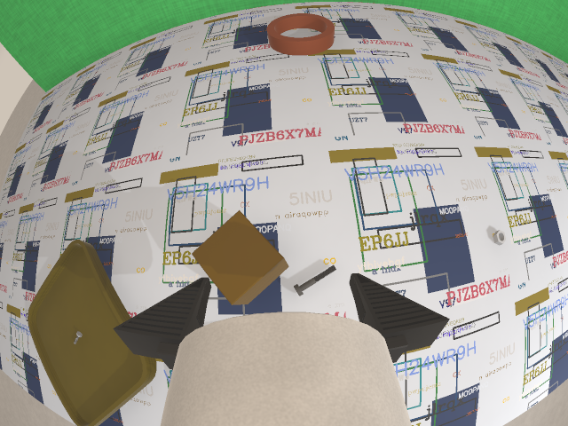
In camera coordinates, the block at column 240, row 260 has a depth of 6.2 in.
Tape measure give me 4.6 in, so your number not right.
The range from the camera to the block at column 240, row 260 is 4.6 in.
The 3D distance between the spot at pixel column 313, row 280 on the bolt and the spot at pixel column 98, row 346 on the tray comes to 6.8 in.
